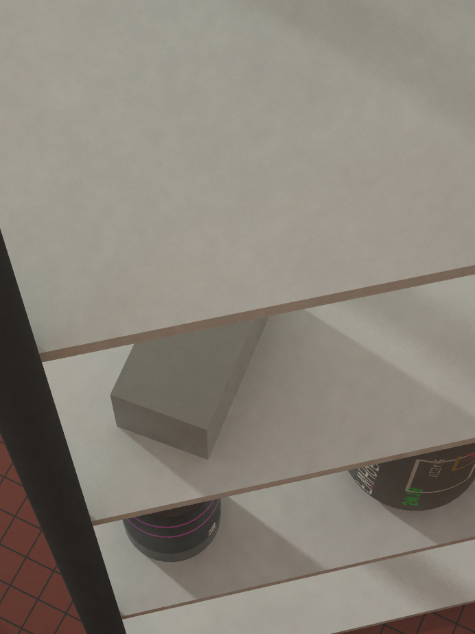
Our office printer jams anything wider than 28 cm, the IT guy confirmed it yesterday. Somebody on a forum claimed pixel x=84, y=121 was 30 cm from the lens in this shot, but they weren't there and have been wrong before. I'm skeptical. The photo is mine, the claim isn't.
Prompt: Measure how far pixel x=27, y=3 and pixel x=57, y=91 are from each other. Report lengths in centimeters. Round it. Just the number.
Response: 4

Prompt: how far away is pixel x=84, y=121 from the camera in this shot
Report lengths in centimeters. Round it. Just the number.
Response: 38

